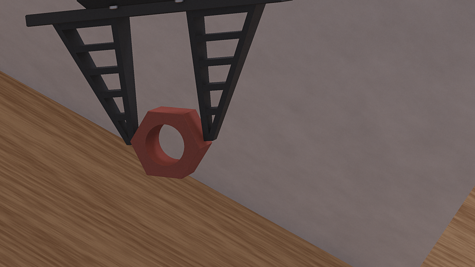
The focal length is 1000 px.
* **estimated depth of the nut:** 50 centimeters
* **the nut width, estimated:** 3 centimeters
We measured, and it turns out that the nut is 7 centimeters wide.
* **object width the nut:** 7 centimeters
